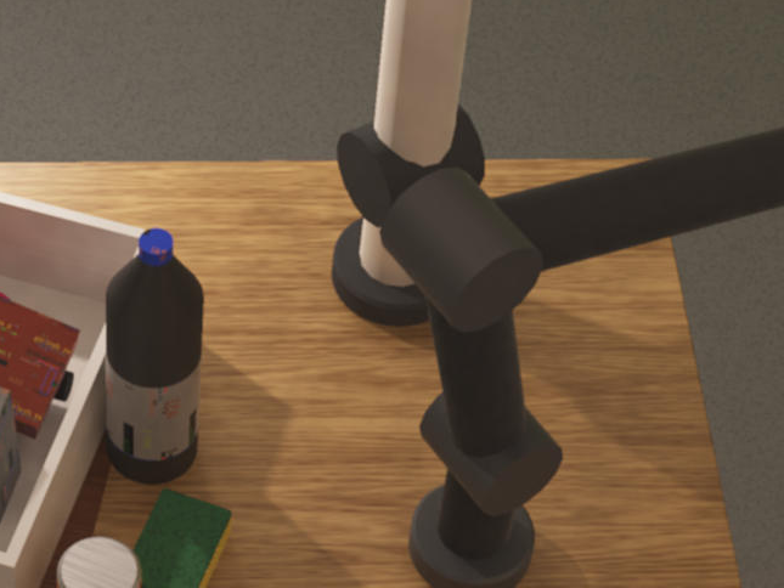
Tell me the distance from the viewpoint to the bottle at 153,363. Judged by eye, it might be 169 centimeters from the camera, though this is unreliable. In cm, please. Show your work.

Physical size ≈ 8.6 cm
Opposite edges: (106, 356), (201, 356)
Apparent size = 201 - 106 = 95 px
Focal length ≈ 2490 px
Depth = focal length × physical size / apparent size = 2490 × 8.6 / 95 = 225.4 cm
